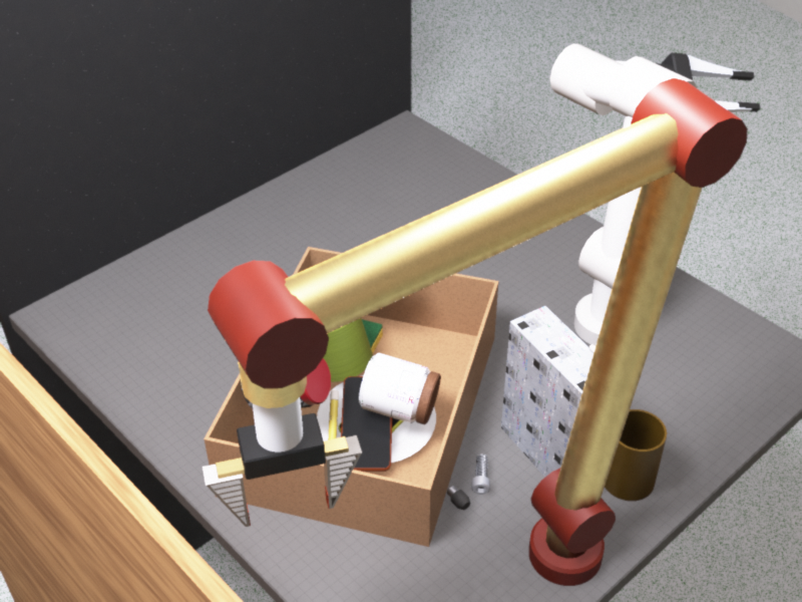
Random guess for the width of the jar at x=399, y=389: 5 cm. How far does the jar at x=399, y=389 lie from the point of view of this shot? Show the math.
True span: about 10.2 cm
Edges: (363, 378), (435, 400)
Apparent span = sqrt((435 - 363)^2 + (400 - 378)^2) = 75 px
Focal length: about 1080 px
Distance from the camera = focal length * true span / apparent span = 1080 * 10.2 / 75 = 146.9 cm
